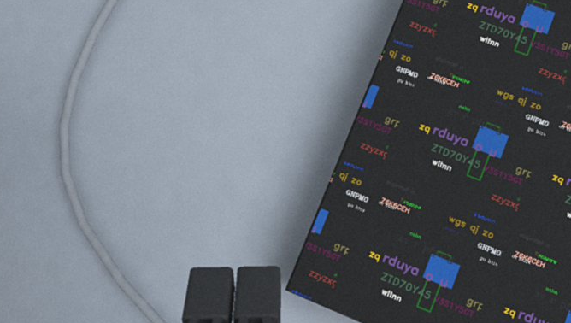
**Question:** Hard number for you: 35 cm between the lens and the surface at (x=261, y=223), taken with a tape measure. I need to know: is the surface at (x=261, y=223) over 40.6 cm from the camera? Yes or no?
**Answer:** no

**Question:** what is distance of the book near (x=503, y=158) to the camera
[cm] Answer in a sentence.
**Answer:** The distance from the camera to the book near (x=503, y=158) is 31.3 cm.

